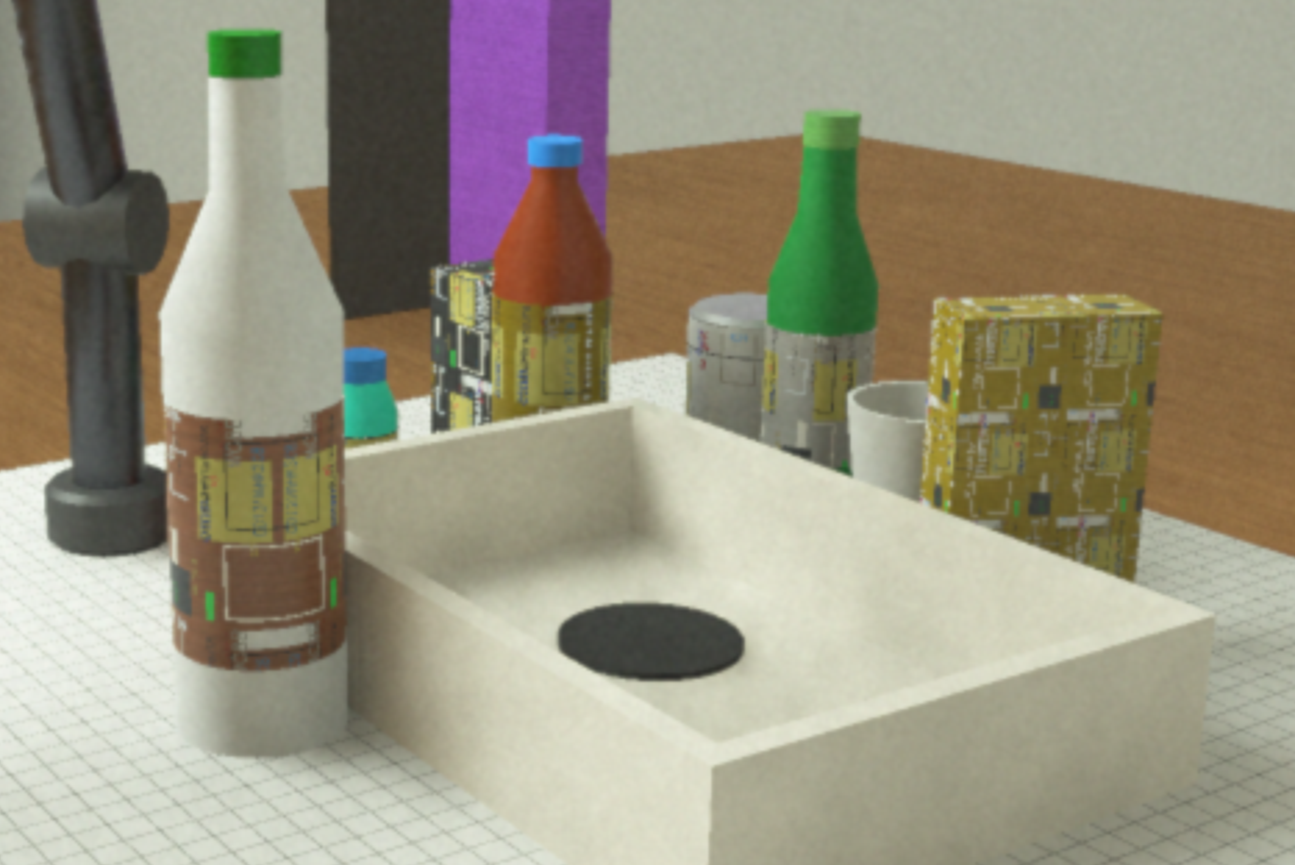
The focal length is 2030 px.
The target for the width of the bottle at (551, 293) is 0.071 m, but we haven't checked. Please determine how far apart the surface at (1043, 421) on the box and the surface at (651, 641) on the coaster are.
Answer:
Around 0.207 m.
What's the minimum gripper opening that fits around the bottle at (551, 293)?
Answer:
Around 0.064 m.
